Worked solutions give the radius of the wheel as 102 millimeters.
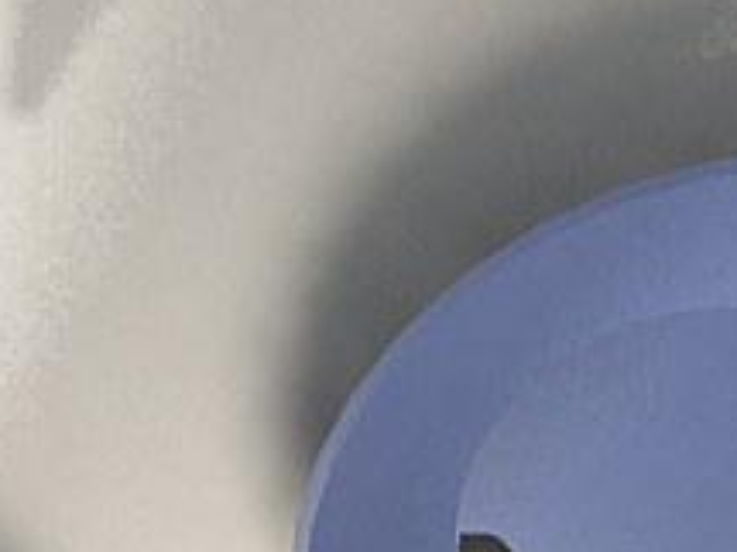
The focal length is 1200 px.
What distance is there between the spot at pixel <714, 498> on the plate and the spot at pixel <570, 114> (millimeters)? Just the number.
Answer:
89
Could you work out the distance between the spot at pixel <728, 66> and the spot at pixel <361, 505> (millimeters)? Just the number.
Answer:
105
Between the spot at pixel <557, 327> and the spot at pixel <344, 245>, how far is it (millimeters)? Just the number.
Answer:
43
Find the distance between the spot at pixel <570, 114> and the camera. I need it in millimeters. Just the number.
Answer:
230
